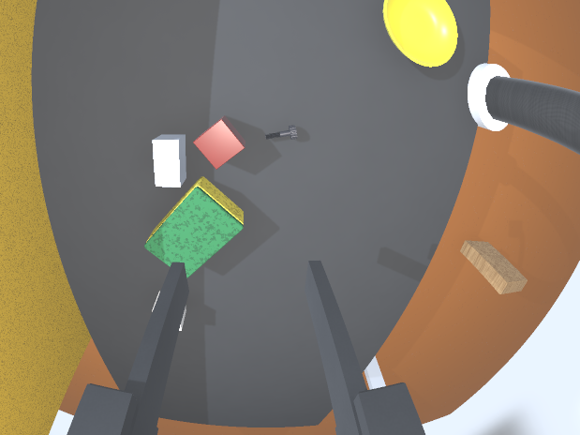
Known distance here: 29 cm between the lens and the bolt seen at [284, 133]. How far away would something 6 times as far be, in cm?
174
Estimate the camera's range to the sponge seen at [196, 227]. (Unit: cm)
29.4
